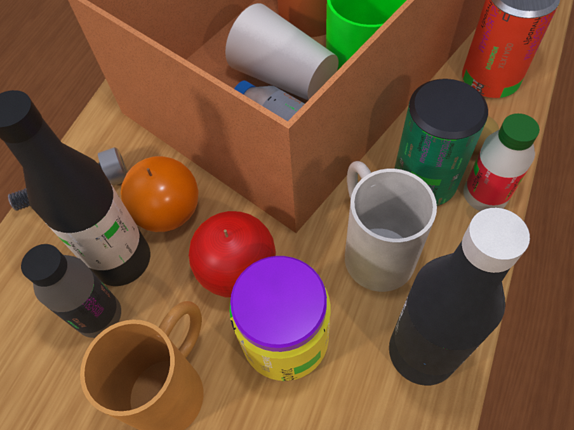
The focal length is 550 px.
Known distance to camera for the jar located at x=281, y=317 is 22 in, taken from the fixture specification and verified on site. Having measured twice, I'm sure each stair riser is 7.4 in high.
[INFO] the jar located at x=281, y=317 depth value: 22 in
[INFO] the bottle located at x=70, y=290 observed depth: 23.4 in
